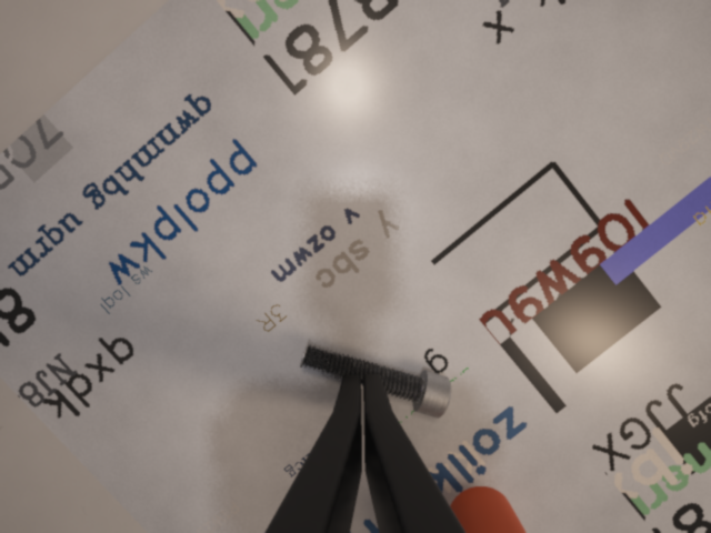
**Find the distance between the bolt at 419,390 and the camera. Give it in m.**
0.145 m

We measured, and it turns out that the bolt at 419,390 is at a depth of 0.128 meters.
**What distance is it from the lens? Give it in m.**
0.128 m

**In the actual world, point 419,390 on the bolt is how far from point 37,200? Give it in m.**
0.141 m

